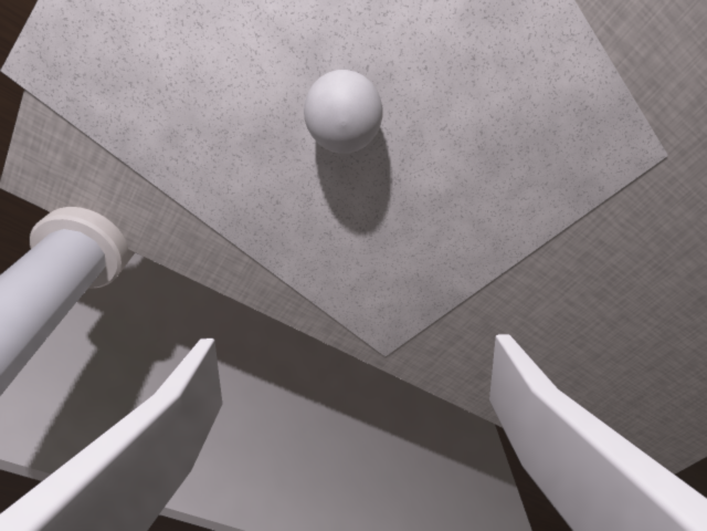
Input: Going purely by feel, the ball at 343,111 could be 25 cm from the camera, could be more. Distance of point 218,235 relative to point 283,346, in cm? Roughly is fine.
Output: 46 cm
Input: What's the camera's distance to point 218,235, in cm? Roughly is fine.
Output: 47 cm
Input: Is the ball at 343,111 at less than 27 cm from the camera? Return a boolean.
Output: false
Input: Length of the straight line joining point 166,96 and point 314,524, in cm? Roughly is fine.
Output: 60 cm
